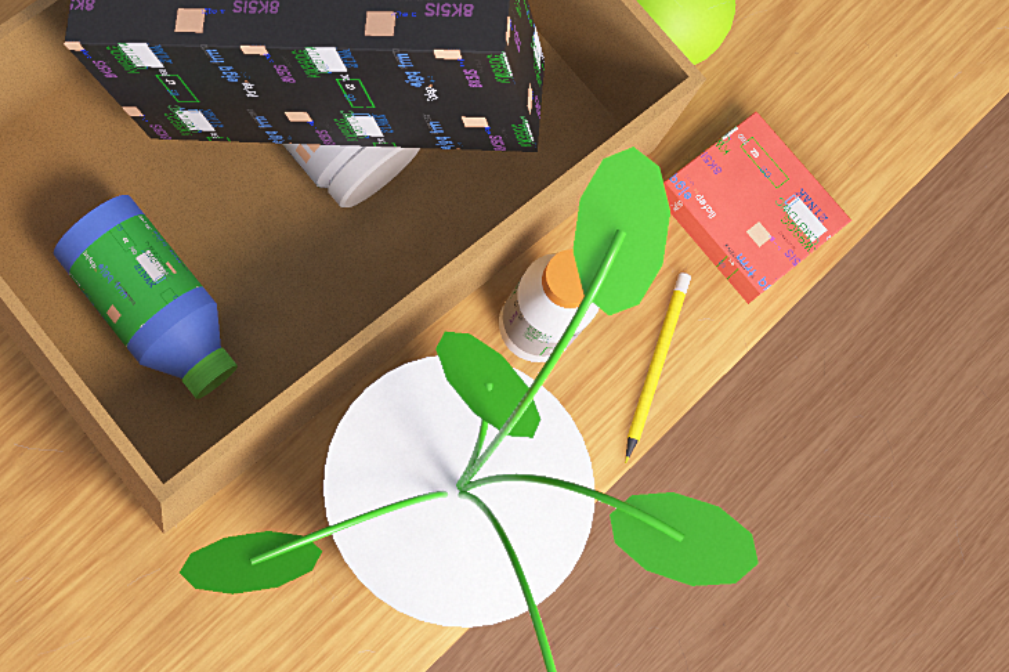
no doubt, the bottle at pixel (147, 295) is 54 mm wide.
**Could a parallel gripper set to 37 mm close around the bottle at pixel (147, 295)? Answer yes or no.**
no

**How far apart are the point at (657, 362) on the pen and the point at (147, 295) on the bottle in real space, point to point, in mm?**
304 mm

